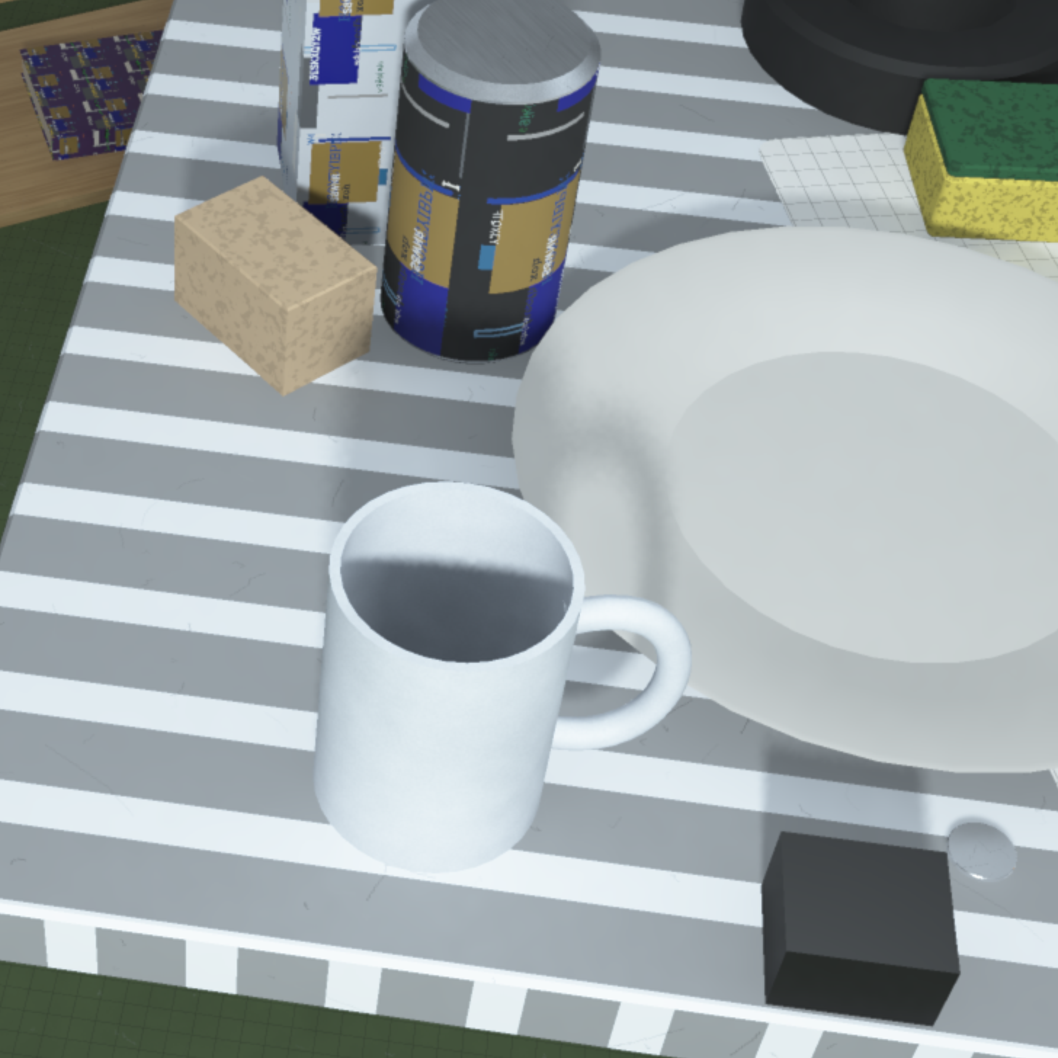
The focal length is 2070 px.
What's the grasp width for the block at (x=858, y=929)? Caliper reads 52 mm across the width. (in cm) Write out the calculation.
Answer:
True size ~ 5.2 cm, as given
There's nothing to calculate: the width is 5.2 cm.
